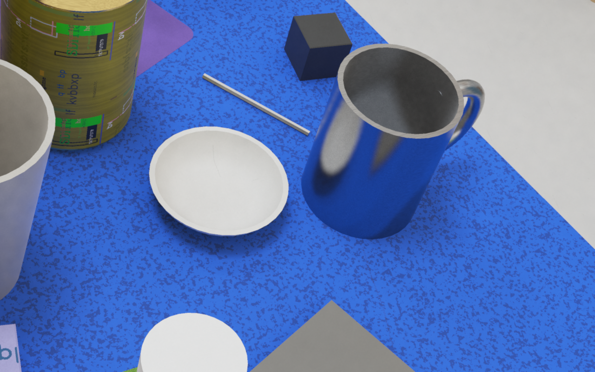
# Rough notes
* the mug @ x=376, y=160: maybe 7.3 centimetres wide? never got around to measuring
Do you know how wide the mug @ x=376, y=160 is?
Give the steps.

Depth ≈ 57.0 cm
Endpoints: (324, 112), (434, 171)
Size in pixels = √((434 − 324)² + (171 − 112)²) = 125 px
Focal length ≈ 1070 px
Actual size = depth × size in pixels / focal length = 57.0 × 125 / 1070 = 6.7 cm
